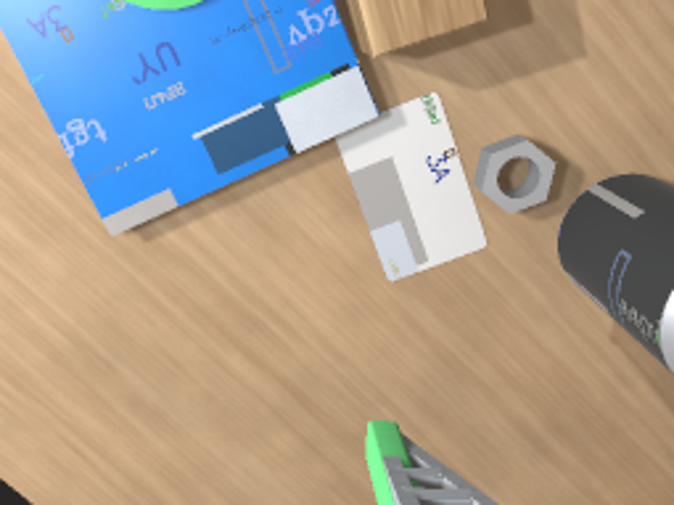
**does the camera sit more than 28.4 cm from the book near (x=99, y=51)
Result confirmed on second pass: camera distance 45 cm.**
yes

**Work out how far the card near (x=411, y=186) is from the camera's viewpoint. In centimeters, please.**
51

